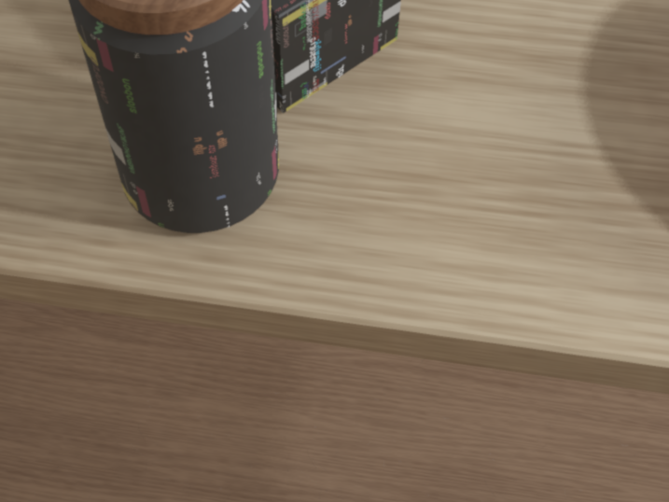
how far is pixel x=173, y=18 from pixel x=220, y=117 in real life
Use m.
About 0.059 metres.
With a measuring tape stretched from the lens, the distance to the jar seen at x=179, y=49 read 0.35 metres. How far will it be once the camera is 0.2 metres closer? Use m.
0.15 metres.
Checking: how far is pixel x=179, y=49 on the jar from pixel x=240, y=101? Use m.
About 0.046 metres.
